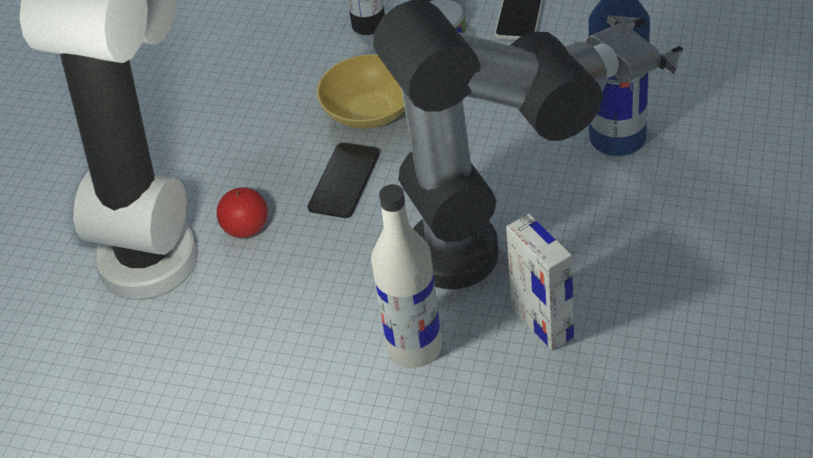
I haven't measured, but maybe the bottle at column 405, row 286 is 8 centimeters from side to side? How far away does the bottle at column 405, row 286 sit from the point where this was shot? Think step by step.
Real size ≈ 7.5 cm
Endpoints: (374, 280), (433, 272)
Size in pixels = sqrt((433 - 374)^2 + (280 - 272)^2) = 60 px
Focal length ≈ 1360 px
Distance from the camera = focal length * real size / size in pixels = 1360 * 7.5 / 60 = 170.0 cm
